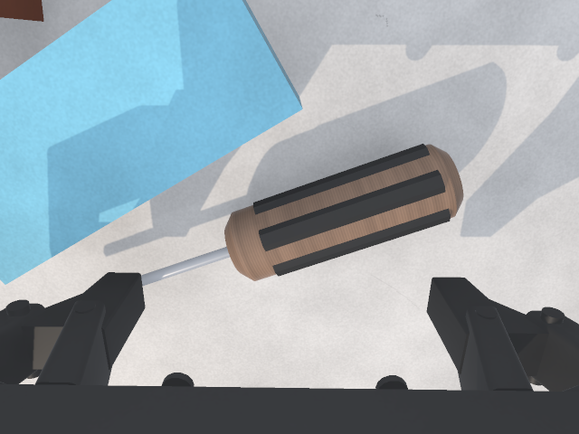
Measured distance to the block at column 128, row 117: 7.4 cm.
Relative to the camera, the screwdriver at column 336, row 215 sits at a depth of 8.3 cm.
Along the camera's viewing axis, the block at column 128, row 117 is 7.4 cm out.
